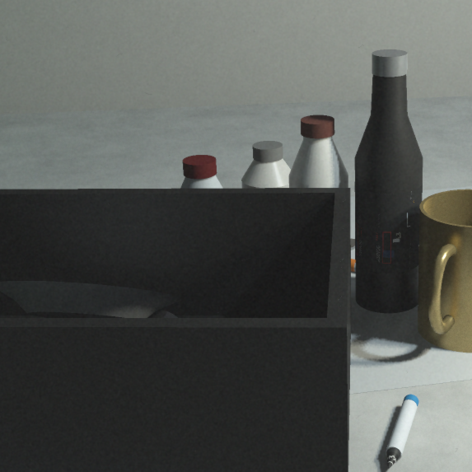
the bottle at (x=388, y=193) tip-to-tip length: 0.235 m.
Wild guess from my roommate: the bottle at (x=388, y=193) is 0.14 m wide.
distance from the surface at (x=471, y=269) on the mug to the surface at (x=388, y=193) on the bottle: 0.105 m.
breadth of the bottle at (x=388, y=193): 0.058 m.
